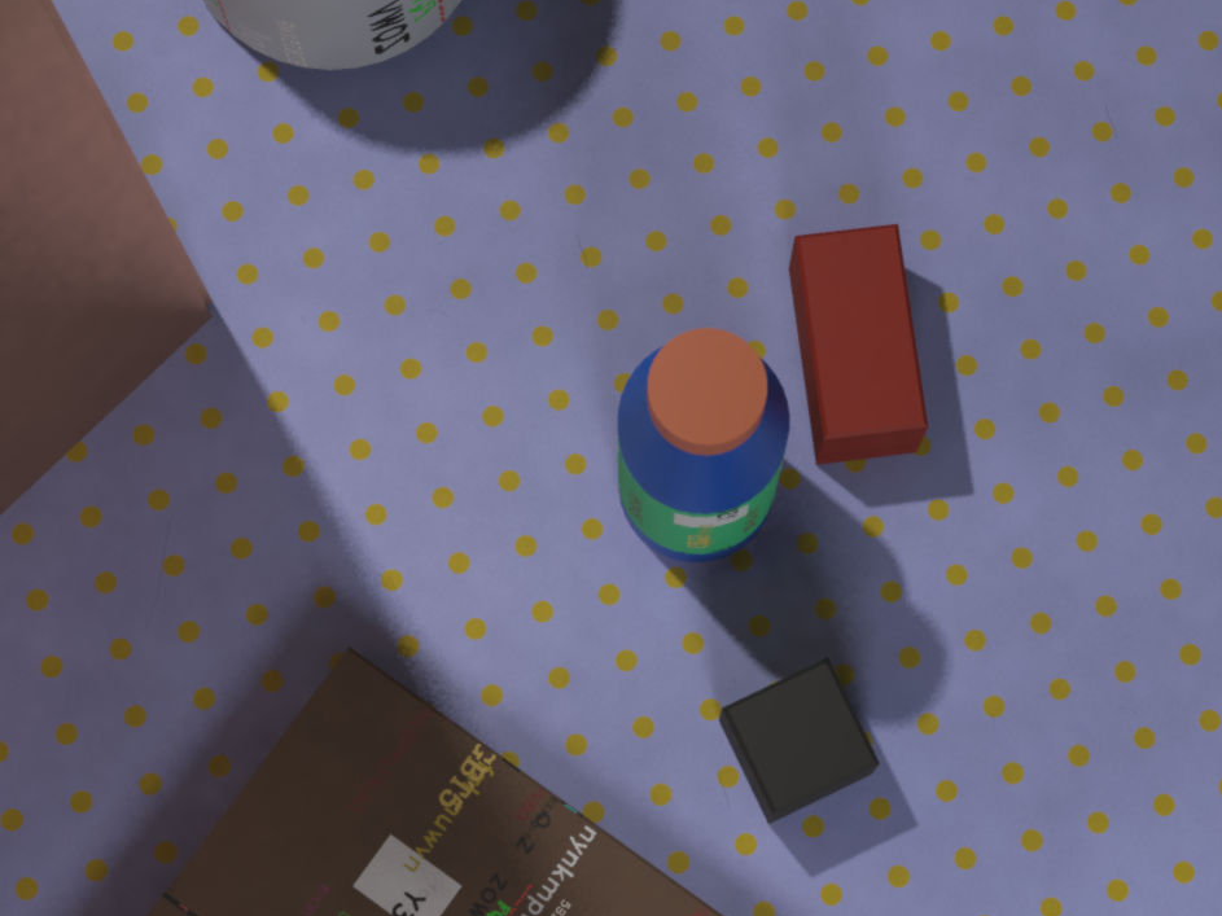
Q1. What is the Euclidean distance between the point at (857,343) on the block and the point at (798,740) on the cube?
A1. 0.113 m

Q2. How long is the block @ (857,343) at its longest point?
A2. 0.066 m

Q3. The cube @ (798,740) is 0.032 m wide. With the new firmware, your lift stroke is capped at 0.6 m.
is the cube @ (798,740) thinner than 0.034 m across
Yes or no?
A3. yes

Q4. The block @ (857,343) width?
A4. 0.03 m

